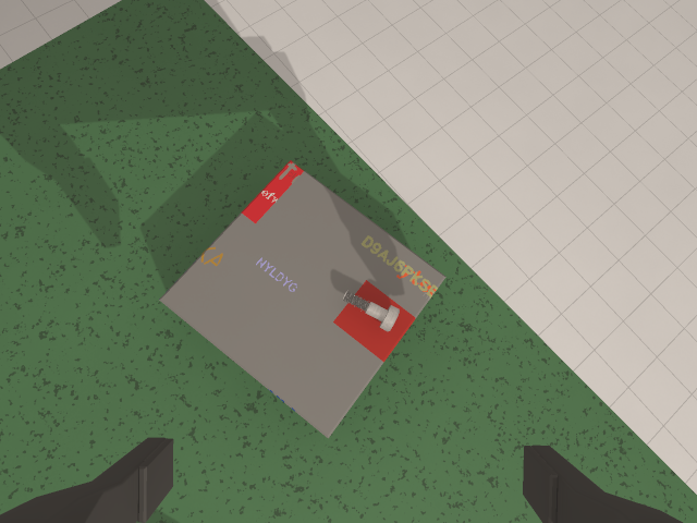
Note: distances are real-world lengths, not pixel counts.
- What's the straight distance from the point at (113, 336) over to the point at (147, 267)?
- 0.032 meters.
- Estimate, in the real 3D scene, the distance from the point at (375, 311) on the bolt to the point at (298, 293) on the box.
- 0.03 meters.
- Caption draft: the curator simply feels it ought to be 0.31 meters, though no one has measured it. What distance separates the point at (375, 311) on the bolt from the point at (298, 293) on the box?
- 0.03 meters.
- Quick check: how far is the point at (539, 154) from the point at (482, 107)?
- 0.038 meters.
